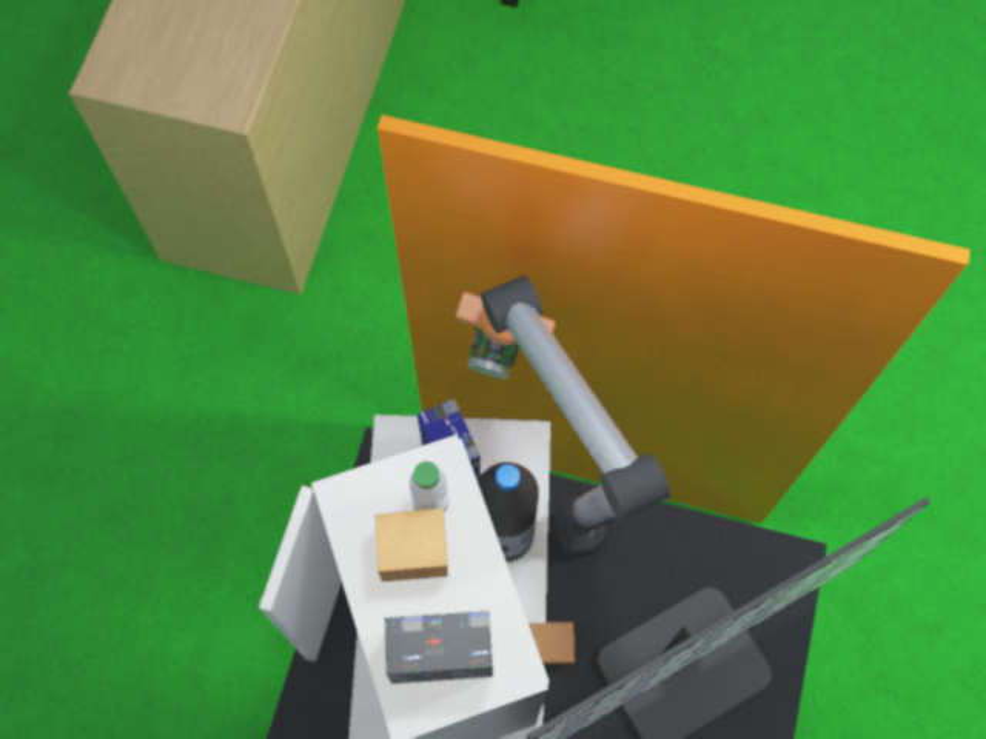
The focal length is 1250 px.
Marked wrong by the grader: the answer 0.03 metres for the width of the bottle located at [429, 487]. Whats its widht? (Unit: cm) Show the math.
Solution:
Depth: about 142.5 cm
Opposite edges: (411, 490), (447, 485)
Apparent size = sqrt((447 - 411)^2 + (490 - 485)^2) = 36 px
True size = depth * apparent size / focal length = 142.5 * 36 / 1250 = 4.1 cm
